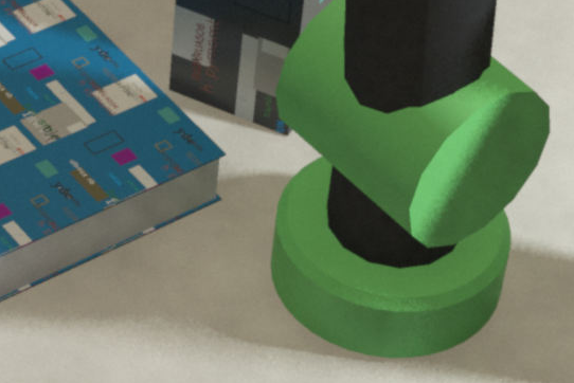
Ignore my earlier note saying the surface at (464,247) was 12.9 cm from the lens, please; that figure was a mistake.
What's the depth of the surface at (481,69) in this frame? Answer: Its depth is about 98.3 cm.
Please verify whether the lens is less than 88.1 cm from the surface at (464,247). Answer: no
